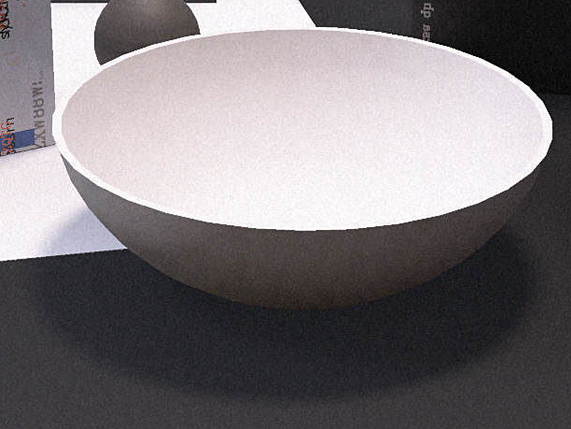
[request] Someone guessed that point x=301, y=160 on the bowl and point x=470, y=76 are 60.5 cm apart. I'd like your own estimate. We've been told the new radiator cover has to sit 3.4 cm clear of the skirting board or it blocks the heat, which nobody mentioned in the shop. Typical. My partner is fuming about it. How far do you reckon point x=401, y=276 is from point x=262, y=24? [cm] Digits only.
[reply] 28.6
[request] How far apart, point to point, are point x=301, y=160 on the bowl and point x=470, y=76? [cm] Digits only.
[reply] 6.9
